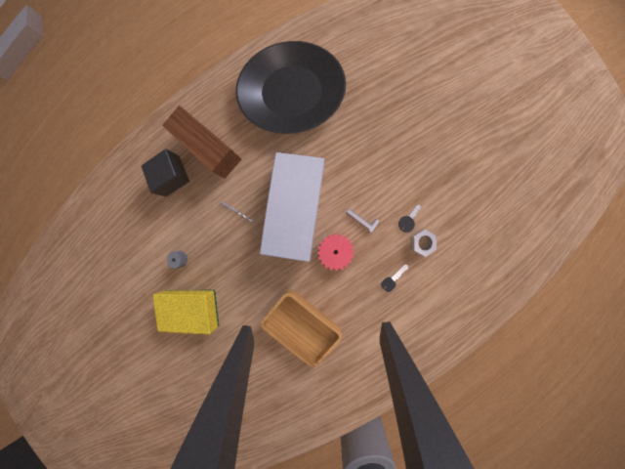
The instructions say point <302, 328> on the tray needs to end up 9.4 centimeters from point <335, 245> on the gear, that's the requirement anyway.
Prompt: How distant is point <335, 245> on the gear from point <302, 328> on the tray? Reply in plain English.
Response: Going straight from point <302, 328> on the tray to point <335, 245> on the gear covers 12.5 centimeters.

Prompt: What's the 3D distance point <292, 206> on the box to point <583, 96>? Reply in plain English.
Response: Measured point to point, point <292, 206> on the box and point <583, 96> are 64.5 centimeters apart.

